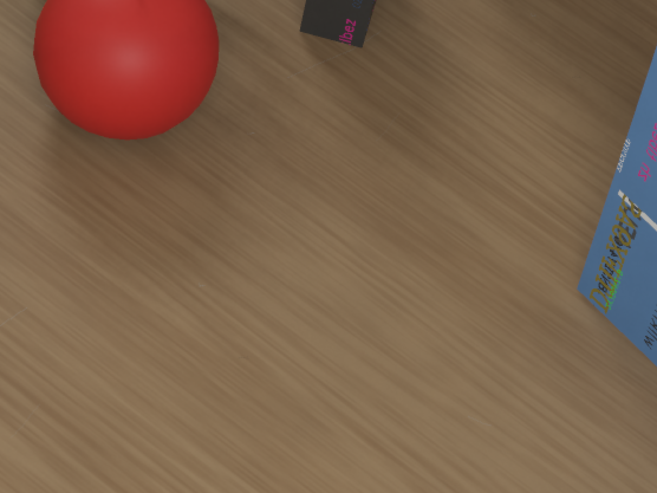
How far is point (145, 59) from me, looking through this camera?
~1.44 m
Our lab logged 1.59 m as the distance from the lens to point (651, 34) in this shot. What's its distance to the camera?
1.59 m
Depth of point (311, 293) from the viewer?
~1.45 m
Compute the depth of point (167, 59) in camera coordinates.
~1.44 m
